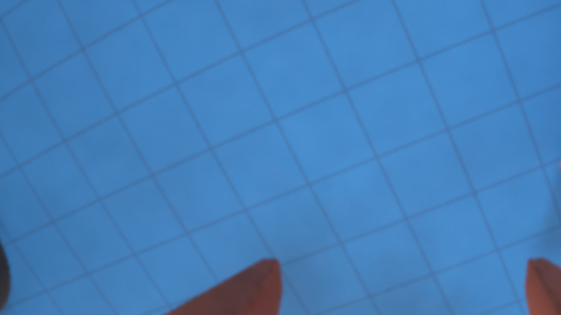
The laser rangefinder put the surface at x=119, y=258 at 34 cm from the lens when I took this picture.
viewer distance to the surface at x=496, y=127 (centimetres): 28
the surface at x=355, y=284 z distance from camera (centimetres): 32
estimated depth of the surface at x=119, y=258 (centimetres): 34
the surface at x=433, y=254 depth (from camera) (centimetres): 31
